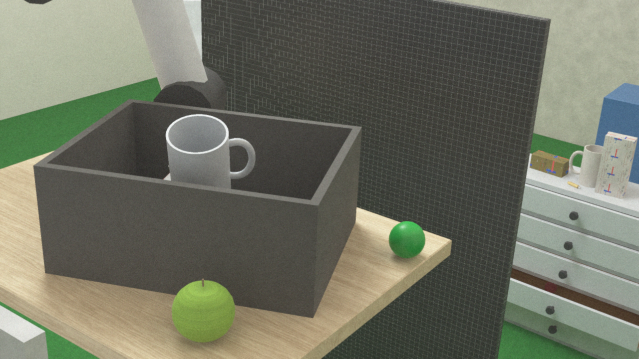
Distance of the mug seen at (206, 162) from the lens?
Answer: 1116 mm
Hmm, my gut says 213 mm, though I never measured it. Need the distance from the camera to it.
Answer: 1116 mm
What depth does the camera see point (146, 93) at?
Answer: 4789 mm
